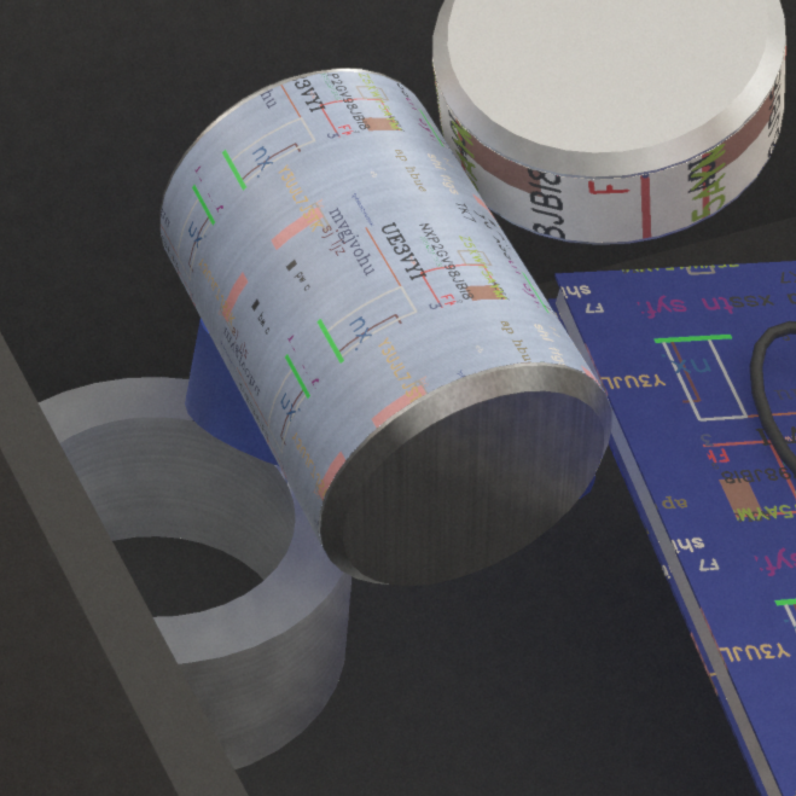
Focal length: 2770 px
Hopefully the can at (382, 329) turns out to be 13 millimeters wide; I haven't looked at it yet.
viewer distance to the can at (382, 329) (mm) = 623
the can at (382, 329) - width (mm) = 72
